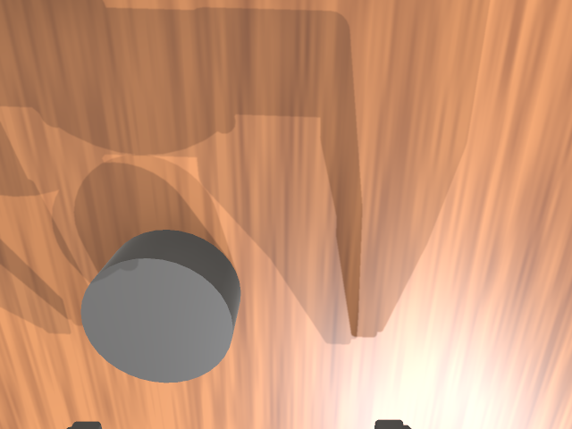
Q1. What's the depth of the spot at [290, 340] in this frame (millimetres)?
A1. 117 mm.

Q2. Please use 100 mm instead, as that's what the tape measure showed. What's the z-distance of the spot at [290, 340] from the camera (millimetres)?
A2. 100 mm.

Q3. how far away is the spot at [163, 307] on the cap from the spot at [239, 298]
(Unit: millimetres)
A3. 18 mm.

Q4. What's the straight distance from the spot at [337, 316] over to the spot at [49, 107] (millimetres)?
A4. 74 mm.

